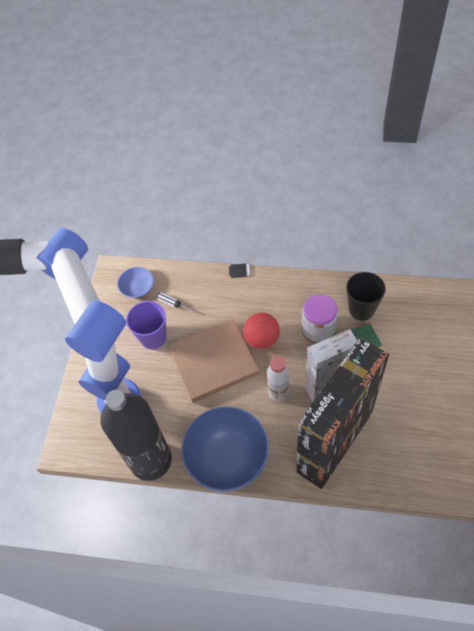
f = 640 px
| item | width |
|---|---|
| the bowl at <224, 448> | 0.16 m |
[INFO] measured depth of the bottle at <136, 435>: 1.02 m
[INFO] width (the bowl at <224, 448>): 0.16 m
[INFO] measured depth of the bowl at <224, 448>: 1.23 m
